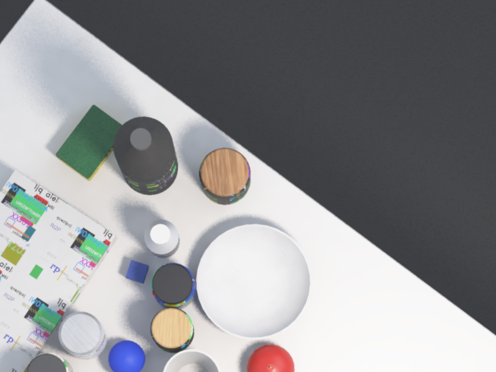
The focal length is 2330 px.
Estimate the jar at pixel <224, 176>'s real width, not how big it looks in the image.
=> It measures about 0.08 metres.
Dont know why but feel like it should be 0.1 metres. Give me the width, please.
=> Around 0.08 metres across.
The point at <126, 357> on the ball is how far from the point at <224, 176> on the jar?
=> Just about 0.31 metres.
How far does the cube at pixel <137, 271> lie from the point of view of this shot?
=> The camera is 3.58 metres from the cube at pixel <137, 271>.
